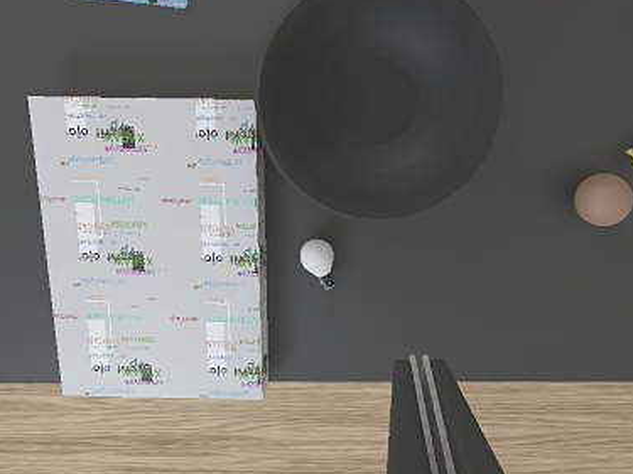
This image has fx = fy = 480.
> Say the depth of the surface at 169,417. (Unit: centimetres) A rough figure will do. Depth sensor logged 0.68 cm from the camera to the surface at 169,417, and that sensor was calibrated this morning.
I think there's been a mix-up: it looks like 143 cm, not 0.68 cm.
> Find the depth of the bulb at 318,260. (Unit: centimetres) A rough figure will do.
38 cm
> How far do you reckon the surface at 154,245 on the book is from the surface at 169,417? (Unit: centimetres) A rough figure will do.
119 cm
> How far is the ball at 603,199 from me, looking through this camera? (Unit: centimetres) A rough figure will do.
34 cm
